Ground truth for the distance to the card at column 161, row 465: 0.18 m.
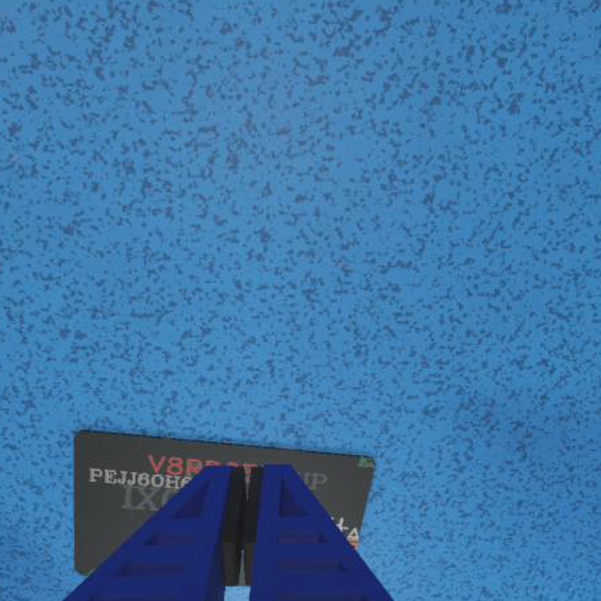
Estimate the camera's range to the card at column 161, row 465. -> 0.18 m
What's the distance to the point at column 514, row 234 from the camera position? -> 0.158 m
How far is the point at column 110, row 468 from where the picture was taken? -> 0.18 m
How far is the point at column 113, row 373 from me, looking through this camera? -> 0.169 m
